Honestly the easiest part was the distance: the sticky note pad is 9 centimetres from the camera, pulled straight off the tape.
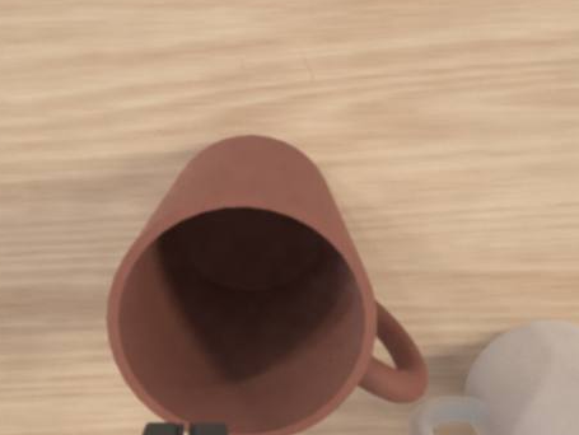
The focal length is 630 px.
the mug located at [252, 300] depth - 26 centimetres.
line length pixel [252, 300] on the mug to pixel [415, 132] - 10 centimetres.
